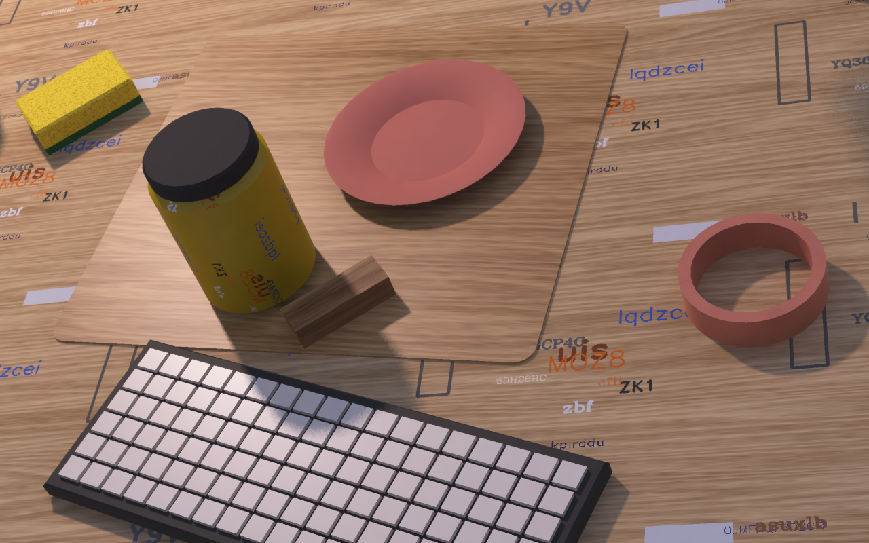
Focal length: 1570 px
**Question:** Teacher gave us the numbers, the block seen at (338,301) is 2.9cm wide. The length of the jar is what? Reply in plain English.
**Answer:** The span of the jar along its longest direction is 12.9cm.

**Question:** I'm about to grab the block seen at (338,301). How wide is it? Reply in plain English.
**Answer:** The physical width of the block seen at (338,301) comes out to 2.9cm.

